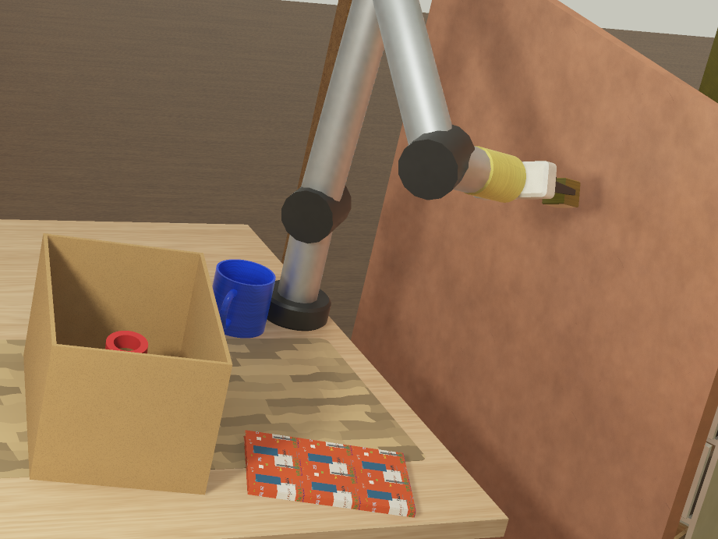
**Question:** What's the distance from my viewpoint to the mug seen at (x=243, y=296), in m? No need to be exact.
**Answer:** 2.5 metres

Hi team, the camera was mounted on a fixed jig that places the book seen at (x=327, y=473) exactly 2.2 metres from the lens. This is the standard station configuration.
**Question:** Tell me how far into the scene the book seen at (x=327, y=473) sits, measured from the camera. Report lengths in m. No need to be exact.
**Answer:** 2.2 metres

